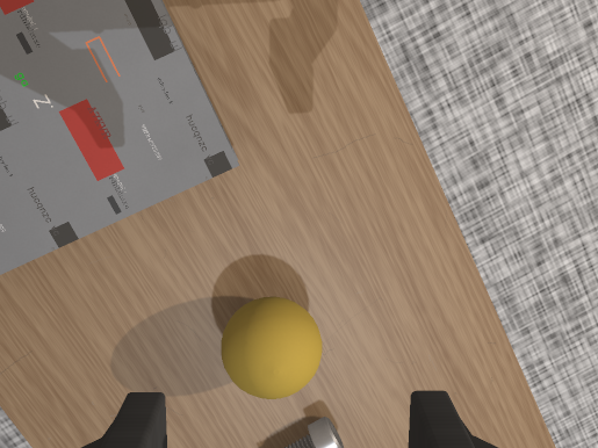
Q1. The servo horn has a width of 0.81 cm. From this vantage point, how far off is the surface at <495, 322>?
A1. Around 32.4 cm

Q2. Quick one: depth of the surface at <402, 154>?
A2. Around 29.5 cm

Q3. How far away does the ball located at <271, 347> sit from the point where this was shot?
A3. Around 26.8 cm

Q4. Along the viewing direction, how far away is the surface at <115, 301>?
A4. Around 29.8 cm

